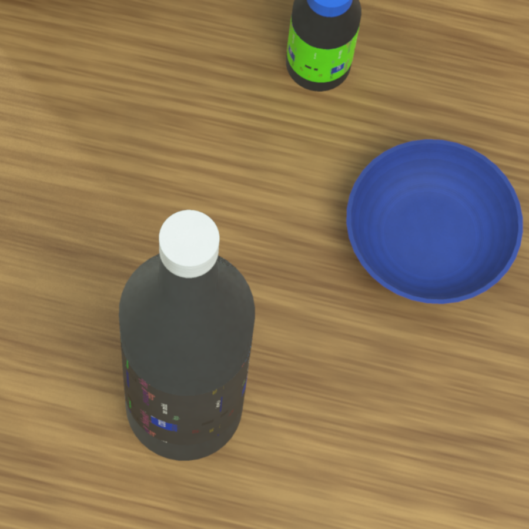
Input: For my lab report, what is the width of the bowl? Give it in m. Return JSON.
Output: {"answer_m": 0.115}
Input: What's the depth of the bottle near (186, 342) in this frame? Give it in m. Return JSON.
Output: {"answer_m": 1.028}
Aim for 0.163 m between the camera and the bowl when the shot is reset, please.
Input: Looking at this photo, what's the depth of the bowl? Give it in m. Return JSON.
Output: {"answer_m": 1.279}
